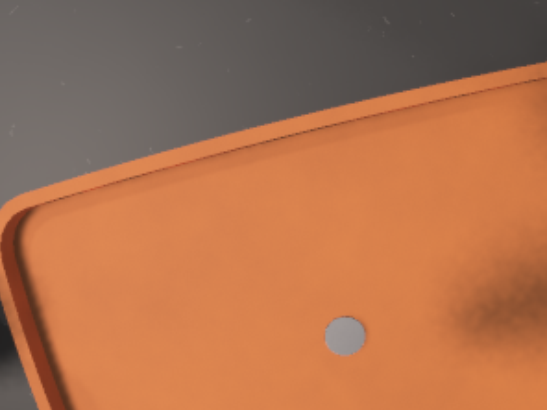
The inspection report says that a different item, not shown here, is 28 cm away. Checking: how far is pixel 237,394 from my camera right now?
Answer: 28 cm
